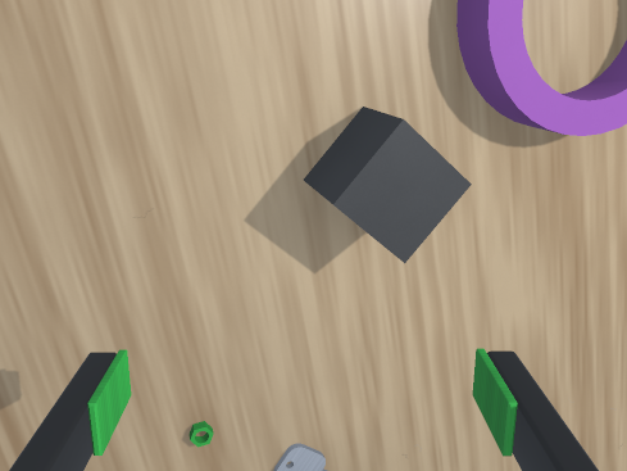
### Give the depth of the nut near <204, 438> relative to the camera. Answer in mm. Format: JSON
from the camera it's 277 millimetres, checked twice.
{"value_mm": 277}

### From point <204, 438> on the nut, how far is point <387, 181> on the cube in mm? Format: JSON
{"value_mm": 144}

